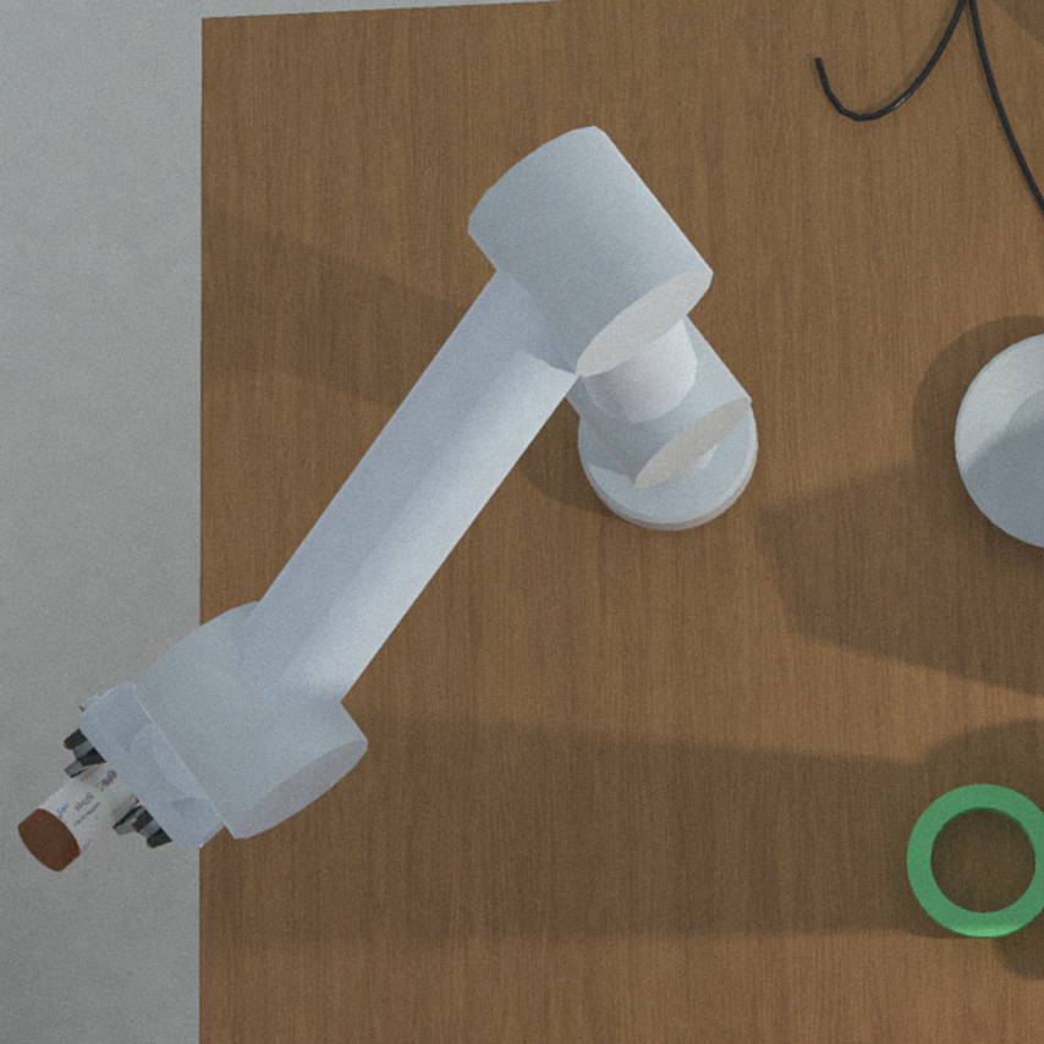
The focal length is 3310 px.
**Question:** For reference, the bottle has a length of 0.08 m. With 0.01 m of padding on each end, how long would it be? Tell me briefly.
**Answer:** It works out to 0.1 m.

